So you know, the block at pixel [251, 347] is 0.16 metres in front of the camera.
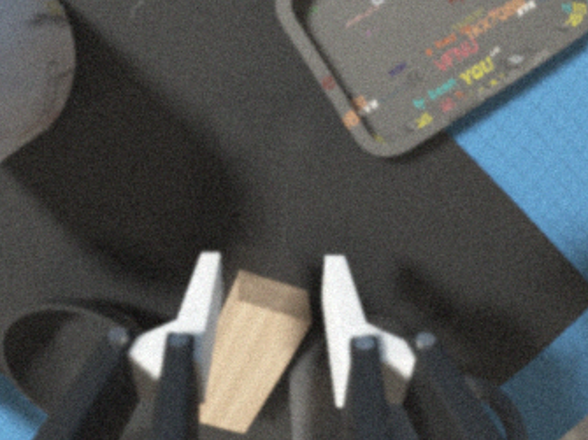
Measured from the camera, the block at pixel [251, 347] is 0.16 metres away.
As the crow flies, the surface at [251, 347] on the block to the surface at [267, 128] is 0.074 metres.
